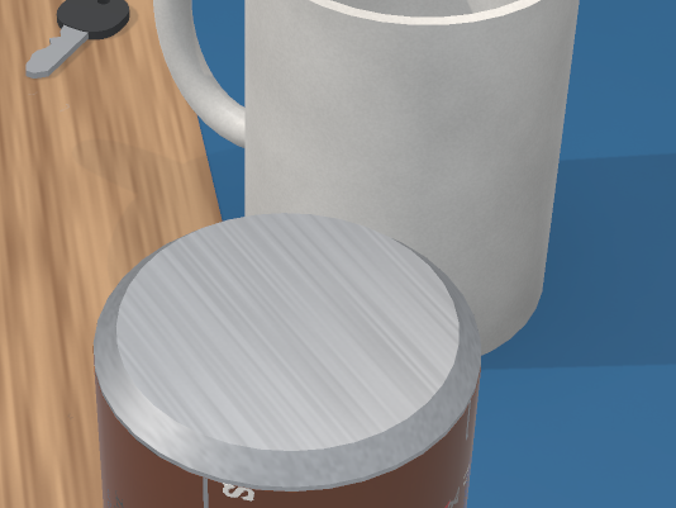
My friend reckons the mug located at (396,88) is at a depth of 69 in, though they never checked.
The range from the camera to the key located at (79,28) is 24 in.
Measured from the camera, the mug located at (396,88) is 18 in away.
